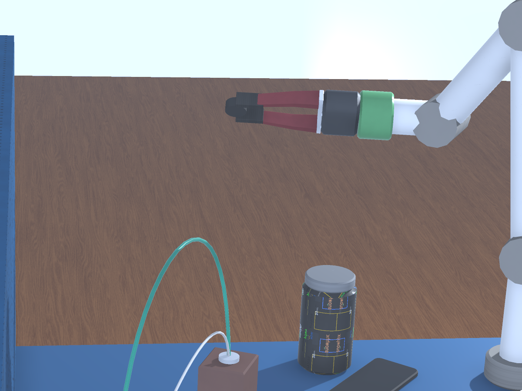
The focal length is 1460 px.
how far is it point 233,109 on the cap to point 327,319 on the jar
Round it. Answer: 33 cm
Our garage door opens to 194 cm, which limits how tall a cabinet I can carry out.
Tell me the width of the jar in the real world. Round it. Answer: 7 cm
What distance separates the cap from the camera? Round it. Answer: 206 cm
